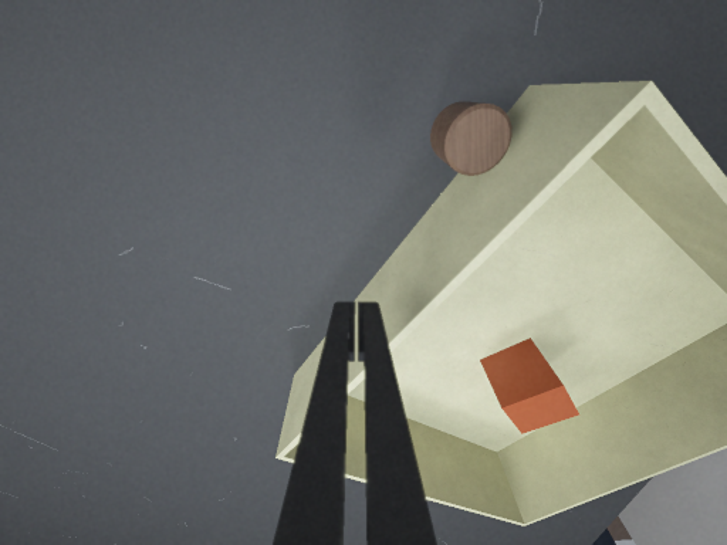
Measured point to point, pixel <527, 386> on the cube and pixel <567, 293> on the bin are 7 cm apart.
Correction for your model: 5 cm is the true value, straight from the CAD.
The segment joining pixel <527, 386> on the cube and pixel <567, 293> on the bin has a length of 5 cm.
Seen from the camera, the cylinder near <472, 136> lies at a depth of 8 cm.
